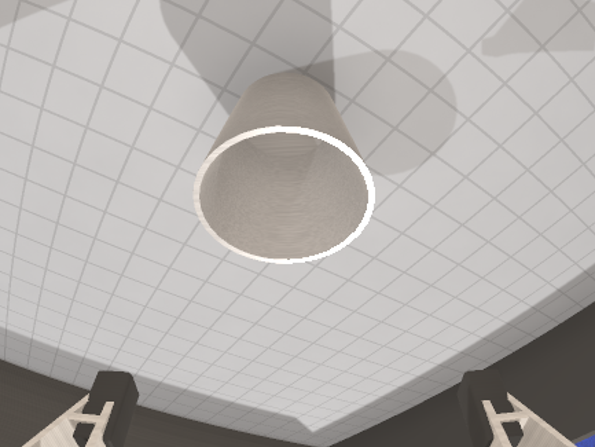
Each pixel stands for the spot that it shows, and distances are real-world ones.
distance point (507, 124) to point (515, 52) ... 51 mm
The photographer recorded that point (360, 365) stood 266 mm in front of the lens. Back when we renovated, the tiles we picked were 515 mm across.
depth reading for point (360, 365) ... 266 mm
